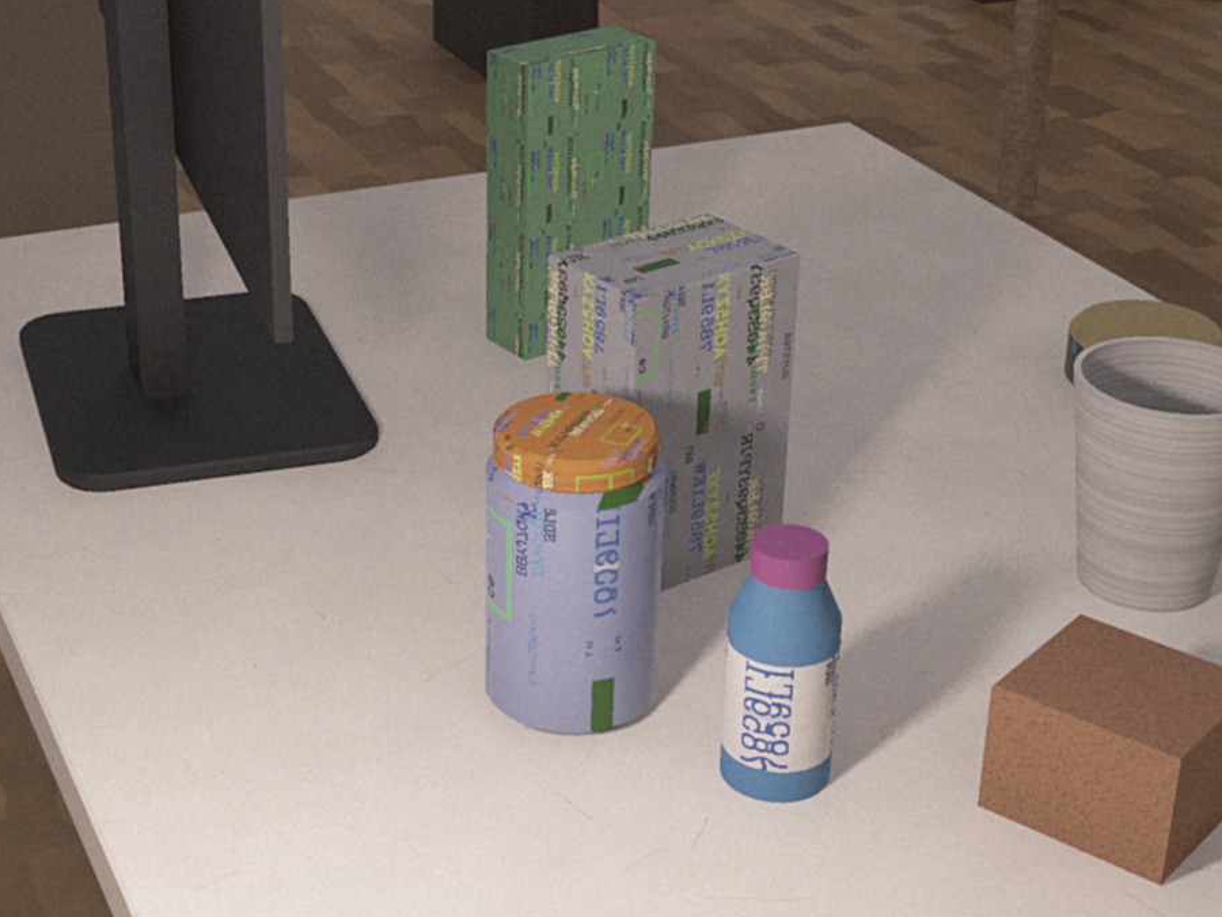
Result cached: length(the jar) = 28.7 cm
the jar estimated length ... 28.7 cm
